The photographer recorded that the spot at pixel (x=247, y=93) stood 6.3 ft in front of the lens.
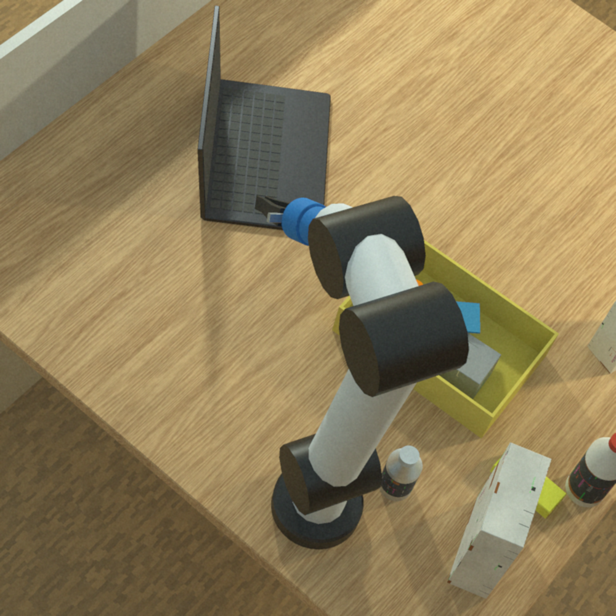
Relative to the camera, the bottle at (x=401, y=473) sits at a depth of 5.2 ft.
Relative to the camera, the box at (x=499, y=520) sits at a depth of 4.9 ft.
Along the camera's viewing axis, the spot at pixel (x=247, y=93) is 6.3 ft out.
